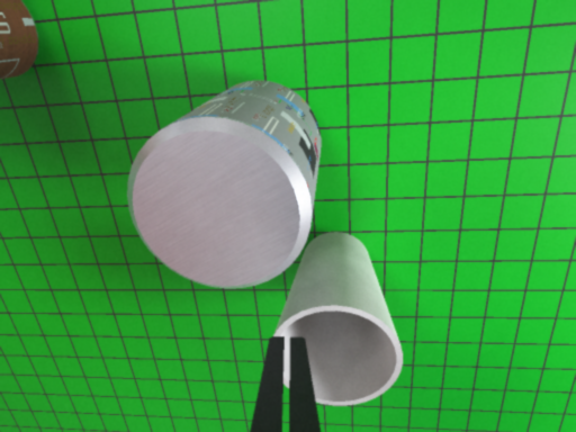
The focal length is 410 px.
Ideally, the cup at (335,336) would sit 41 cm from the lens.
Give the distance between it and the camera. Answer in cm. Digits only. 25.4
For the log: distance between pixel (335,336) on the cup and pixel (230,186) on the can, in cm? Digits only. 14.4
